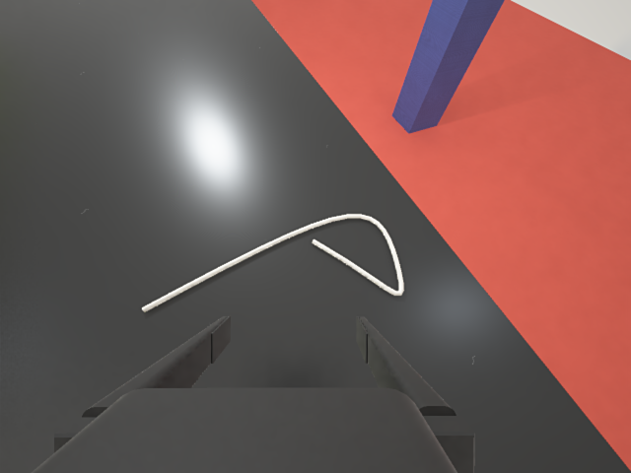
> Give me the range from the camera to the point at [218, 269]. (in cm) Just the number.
26.2
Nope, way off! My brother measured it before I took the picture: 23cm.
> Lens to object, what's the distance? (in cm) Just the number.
23
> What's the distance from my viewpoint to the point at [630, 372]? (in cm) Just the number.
97.6
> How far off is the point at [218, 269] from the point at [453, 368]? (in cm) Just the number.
21.7
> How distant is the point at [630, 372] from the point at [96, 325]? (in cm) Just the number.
166.8
